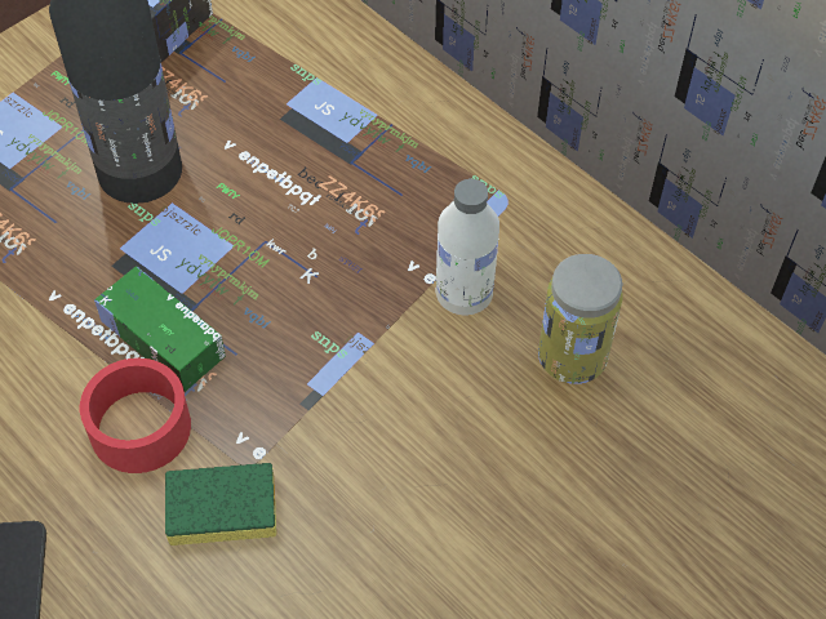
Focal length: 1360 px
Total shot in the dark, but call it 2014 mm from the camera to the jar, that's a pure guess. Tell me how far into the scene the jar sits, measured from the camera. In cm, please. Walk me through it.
True size ≈ 6.4 cm
Opposite edges: (545, 312), (616, 324)
Size in pixels = √((616 - 545)² + (324 - 312)²) = 72 px
Depth = focal length · true size / size in pixels = 1360 · 6.4 / 72 = 120.9 cm
